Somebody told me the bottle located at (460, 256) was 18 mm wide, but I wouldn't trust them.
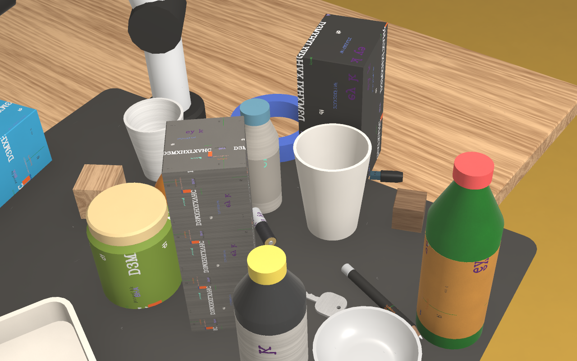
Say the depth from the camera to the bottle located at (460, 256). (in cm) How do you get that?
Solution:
True size ≈ 5.9 cm
Opposite edges: (424, 243), (497, 257)
Apparent size = sqrt((497 - 424)^2 + (257 - 243)^2) = 74 px
Focal length ≈ 750 px
Depth = focal length * true size / apparent size = 750 * 5.9 / 74 = 59.8 cm
